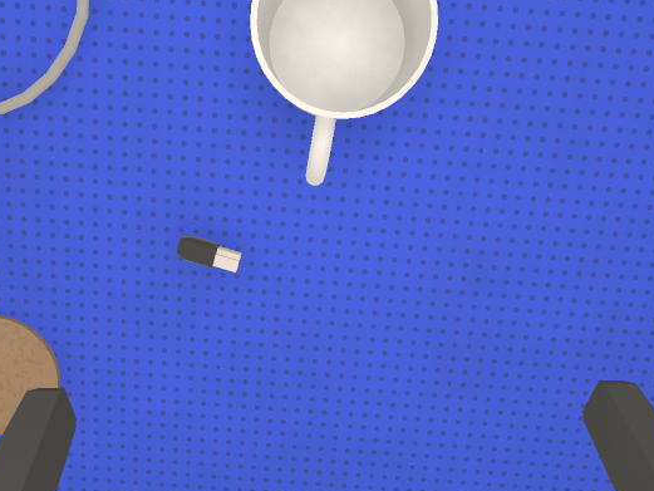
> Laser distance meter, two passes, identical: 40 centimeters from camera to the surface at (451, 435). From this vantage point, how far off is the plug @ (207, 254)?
~35 centimeters
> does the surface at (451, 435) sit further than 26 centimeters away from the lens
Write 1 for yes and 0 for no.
1
